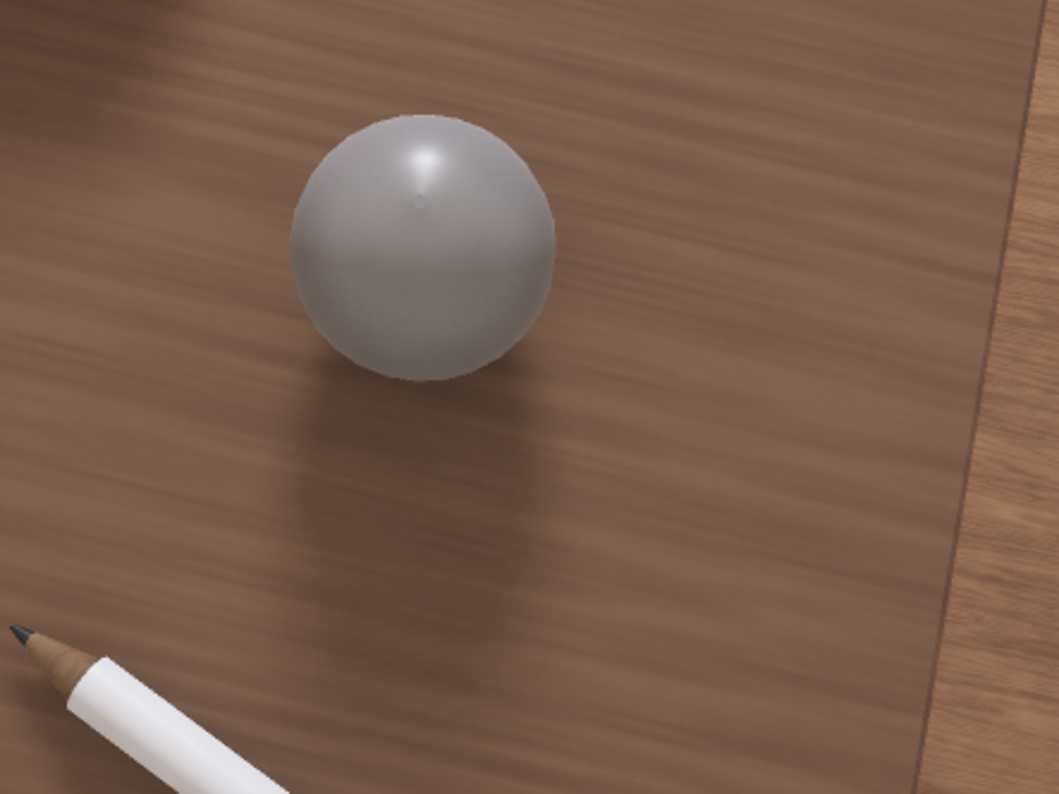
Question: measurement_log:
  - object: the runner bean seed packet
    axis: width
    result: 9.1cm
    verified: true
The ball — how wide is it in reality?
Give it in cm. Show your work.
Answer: Depth ≈ 38.5 cm
Edges: (290, 247), (555, 247)
Size in the image = 555 − 290 = 265 px
Focal length ≈ 1590 px
Real size = depth × size in the image / focal length = 38.5 × 265 / 1590 = 6.4 cm
